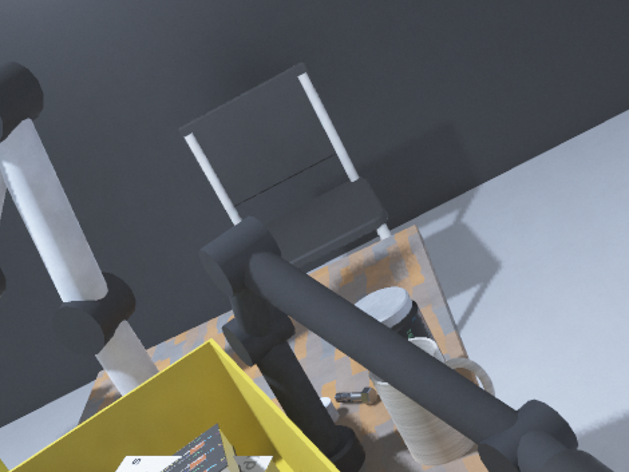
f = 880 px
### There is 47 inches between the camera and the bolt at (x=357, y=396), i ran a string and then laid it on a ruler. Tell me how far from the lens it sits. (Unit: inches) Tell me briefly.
47 inches.

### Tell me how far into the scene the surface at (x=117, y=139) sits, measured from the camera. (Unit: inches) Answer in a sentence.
It's 145.8 inches away.

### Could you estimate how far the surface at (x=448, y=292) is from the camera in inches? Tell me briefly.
125.3 inches.

